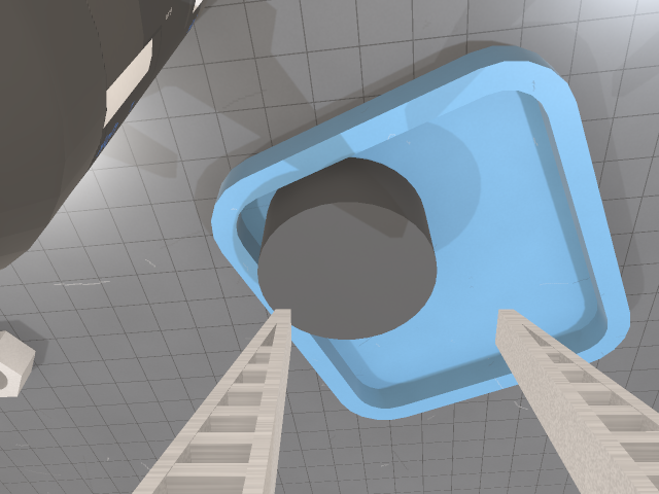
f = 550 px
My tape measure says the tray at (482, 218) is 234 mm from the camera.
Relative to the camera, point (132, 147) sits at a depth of 220 mm.
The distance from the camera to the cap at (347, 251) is 204 mm.
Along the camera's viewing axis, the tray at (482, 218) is 234 mm out.
